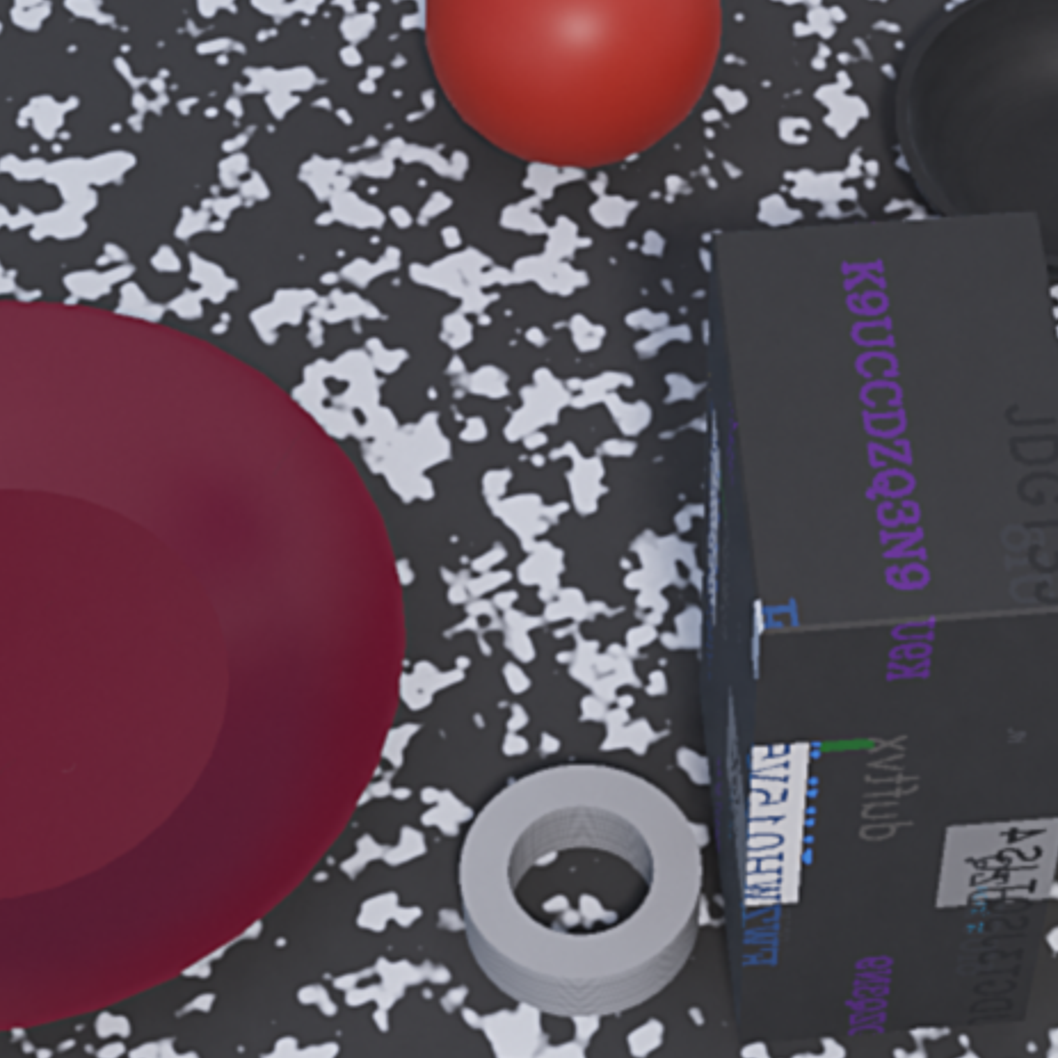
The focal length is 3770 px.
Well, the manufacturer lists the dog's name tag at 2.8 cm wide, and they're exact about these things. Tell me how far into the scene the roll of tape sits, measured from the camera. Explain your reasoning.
Real size ≈ 5.2 cm
Opposite edges: (462, 891), (700, 891)
Size in the image = 700 - 462 = 238 px
Depth = focal length · real size / size in the image = 3770 · 5.2 / 238 = 82.4 cm
